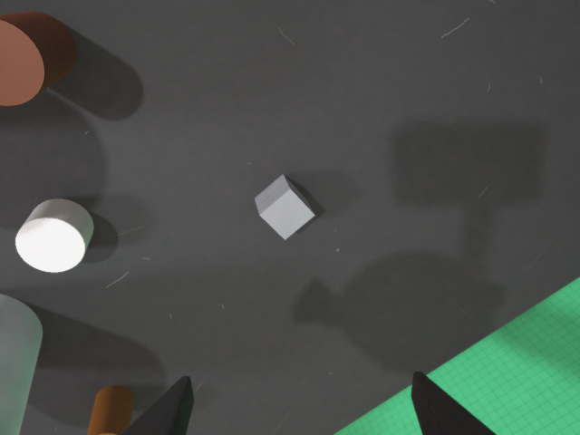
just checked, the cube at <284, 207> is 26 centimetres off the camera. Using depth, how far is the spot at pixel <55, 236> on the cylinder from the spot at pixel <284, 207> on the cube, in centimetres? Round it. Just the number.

13

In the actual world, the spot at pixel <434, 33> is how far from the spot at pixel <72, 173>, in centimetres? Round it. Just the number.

22

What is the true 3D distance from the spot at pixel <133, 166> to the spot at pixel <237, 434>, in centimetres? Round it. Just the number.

25

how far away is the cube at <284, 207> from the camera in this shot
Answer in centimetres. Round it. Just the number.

26

